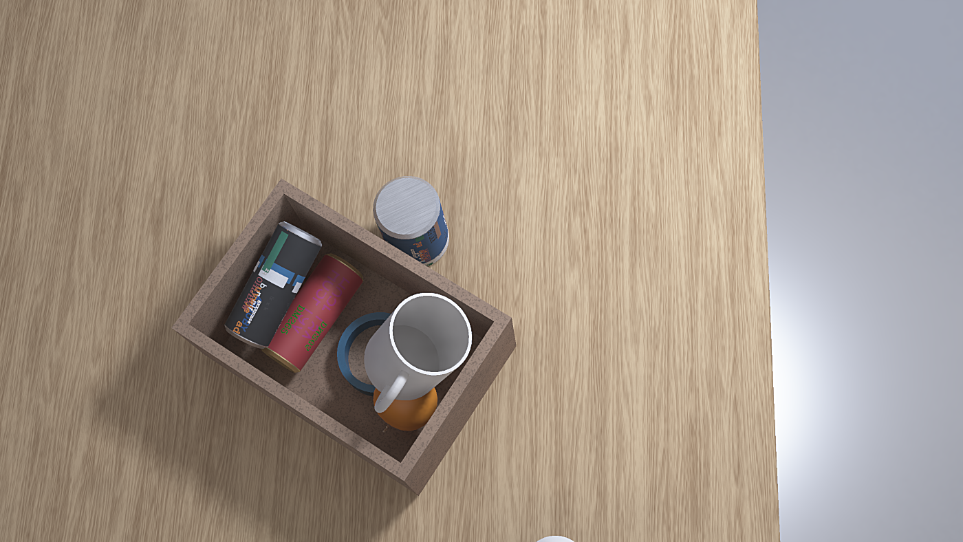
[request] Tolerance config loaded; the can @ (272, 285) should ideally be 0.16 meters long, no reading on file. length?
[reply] 0.14 meters.
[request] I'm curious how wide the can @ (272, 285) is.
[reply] 0.05 meters.
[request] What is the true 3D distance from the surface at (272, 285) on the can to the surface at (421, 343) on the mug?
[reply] 0.17 meters.
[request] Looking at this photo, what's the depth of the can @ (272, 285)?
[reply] 1.24 meters.
